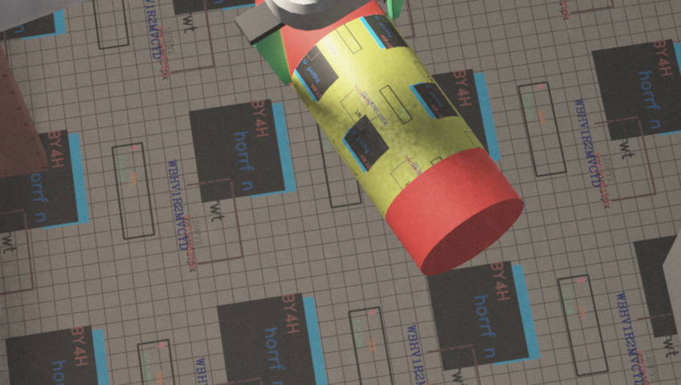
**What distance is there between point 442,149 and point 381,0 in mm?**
about 1273 mm

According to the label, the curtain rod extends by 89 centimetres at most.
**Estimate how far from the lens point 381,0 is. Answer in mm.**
about 2453 mm

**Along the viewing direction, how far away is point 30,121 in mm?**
about 2262 mm

